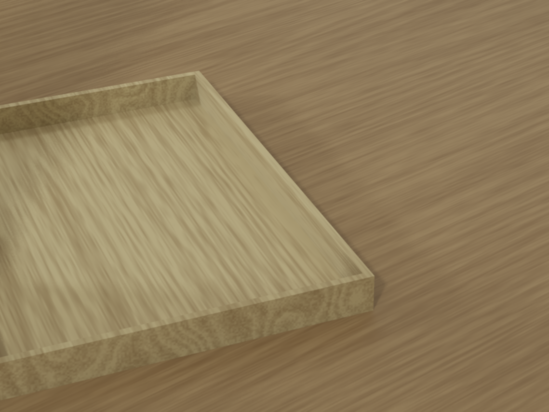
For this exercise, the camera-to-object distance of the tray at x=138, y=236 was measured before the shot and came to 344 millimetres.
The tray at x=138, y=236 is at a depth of 344 millimetres.
